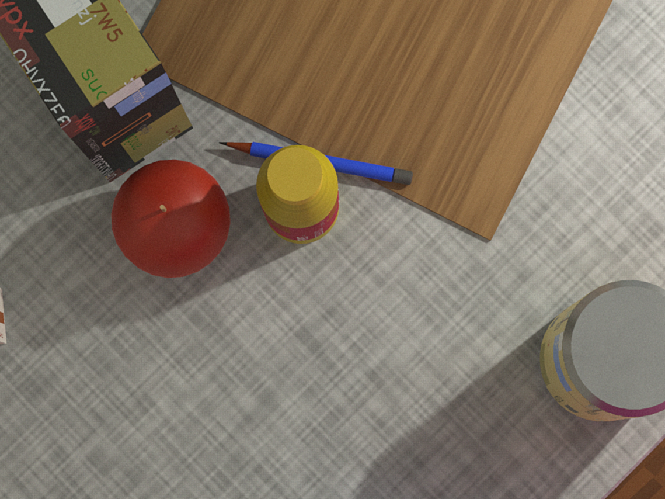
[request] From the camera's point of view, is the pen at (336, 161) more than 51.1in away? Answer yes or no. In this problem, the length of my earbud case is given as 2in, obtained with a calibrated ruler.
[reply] no
